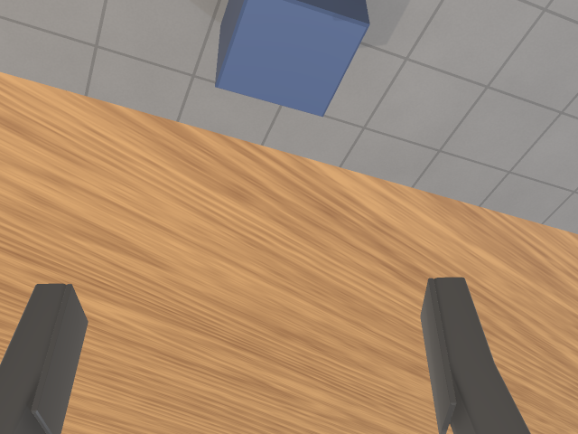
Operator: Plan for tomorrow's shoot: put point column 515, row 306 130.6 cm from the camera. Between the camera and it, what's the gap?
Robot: 37.2 cm
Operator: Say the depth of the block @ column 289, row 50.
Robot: 19.9 cm
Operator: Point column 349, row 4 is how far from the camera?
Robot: 19.7 cm
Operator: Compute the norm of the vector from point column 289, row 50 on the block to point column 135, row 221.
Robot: 14.5 cm
